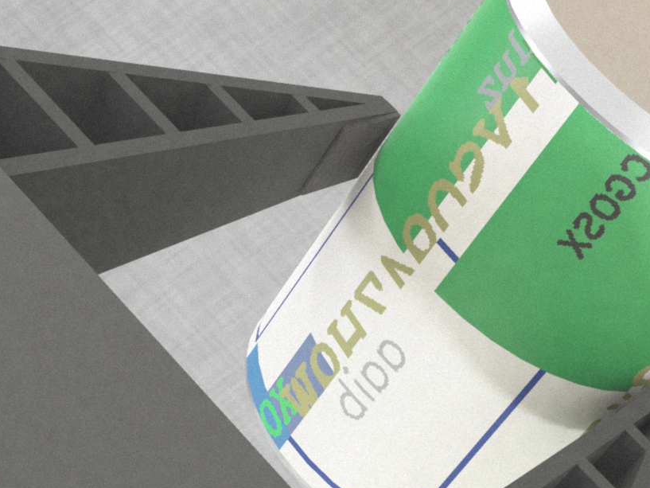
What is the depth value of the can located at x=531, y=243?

27.6 centimeters

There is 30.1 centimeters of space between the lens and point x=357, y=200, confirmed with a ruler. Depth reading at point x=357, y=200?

30.1 centimeters

